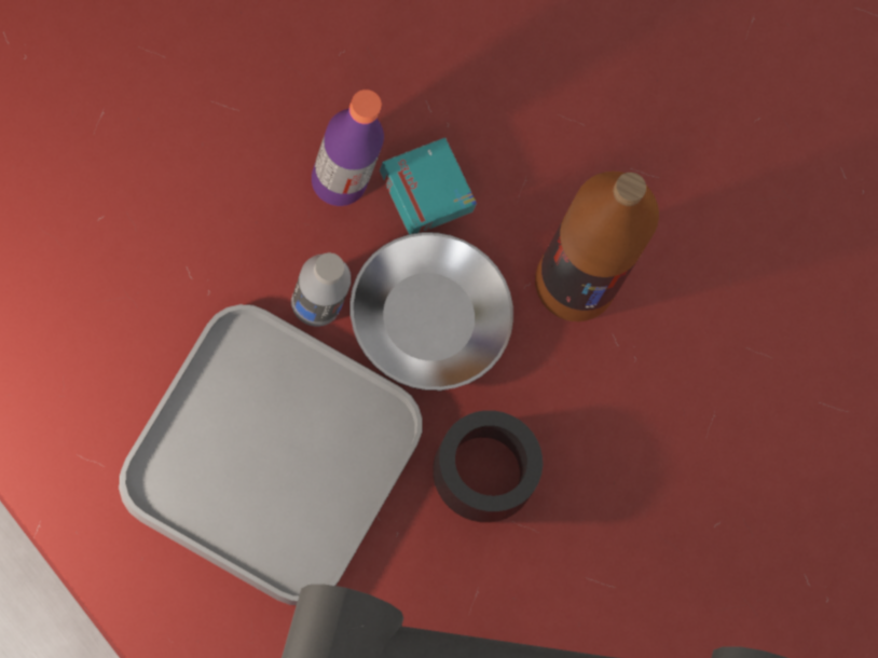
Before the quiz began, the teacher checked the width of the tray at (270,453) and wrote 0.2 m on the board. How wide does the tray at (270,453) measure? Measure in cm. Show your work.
Real size = 20.0 cm (given)
Answer: 20.0 cm
